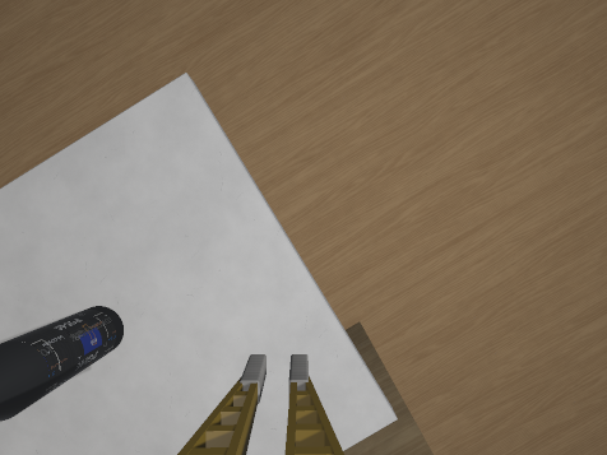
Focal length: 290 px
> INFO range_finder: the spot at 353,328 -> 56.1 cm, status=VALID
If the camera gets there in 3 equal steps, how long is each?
Going by the figure you gave, it's 18.7 cm.
